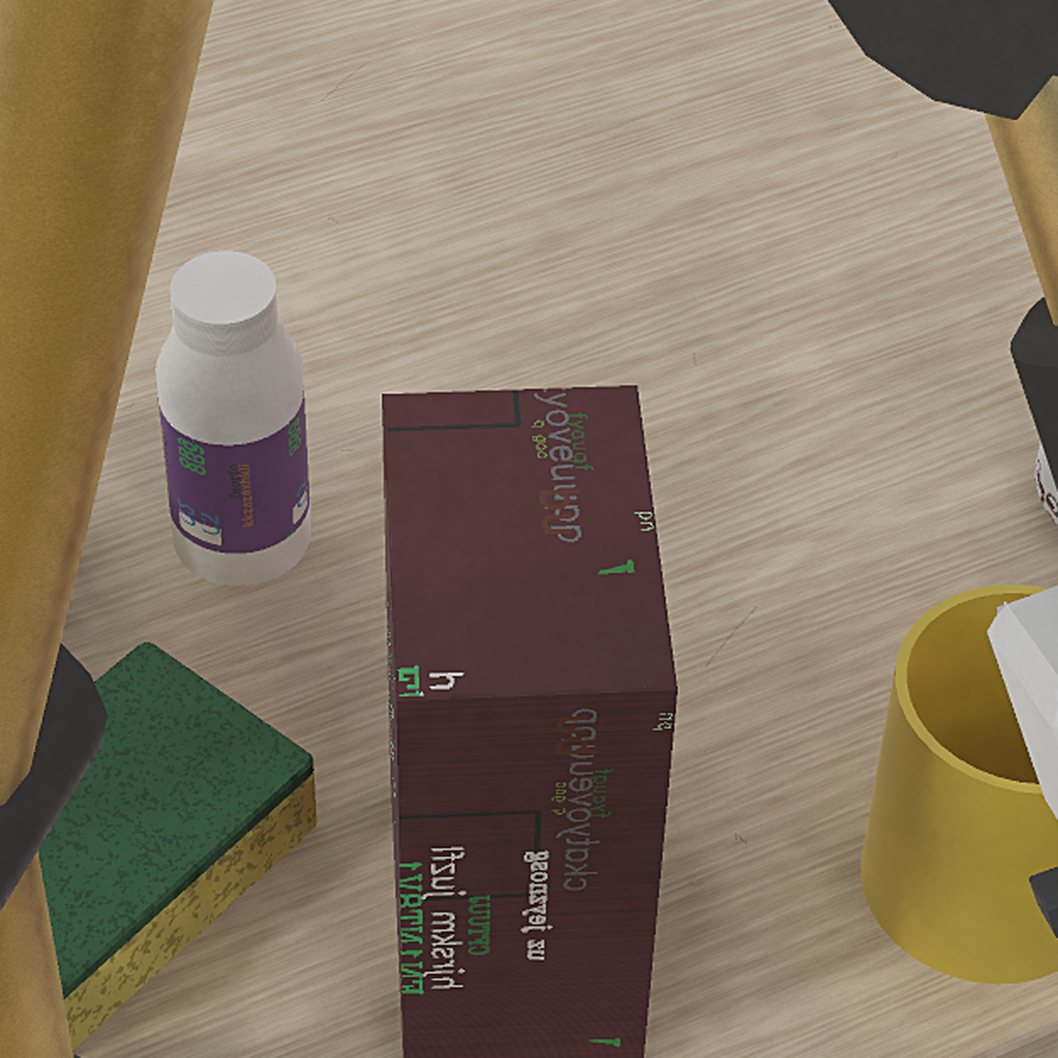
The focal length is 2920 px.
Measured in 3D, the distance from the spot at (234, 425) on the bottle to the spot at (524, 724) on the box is 20.3 centimeters.
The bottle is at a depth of 83.8 centimeters.
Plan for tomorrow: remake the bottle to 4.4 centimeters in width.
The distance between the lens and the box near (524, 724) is 66.6 centimeters.
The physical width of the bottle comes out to 4.2 centimeters.
